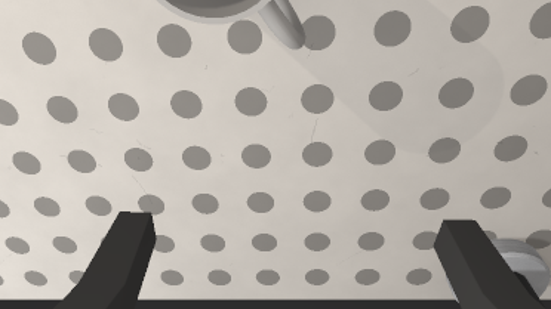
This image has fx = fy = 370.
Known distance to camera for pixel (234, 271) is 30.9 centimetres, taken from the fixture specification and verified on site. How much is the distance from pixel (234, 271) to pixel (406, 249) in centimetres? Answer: Approx. 13.4 centimetres
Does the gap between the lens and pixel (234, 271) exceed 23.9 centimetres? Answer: Yep
